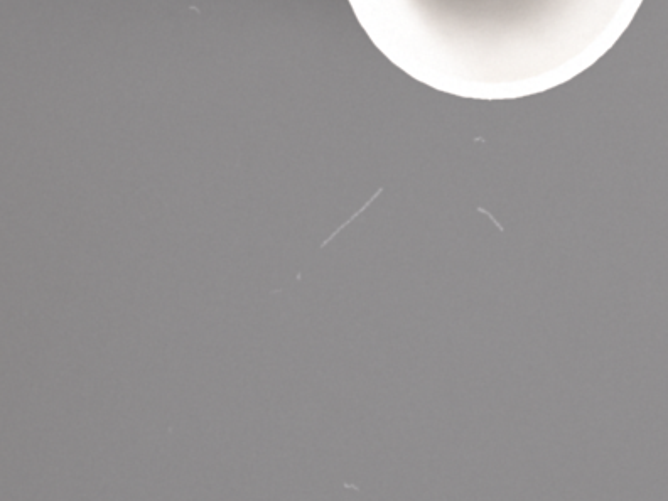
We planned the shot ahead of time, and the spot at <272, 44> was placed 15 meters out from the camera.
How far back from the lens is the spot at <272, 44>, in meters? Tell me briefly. That 15 meters doesn't fit this picture. I'd estimate 0.31 meters.
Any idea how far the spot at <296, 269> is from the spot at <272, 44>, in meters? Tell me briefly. Somewhere around 0.08 meters.
